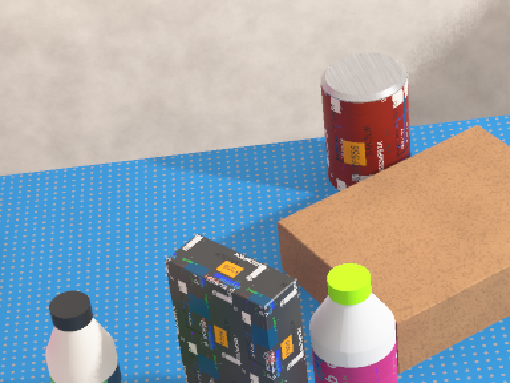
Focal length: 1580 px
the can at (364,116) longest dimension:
107 mm
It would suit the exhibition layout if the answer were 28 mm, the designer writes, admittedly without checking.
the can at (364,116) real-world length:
107 mm
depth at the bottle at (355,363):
1121 mm
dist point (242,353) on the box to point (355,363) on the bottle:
81 mm
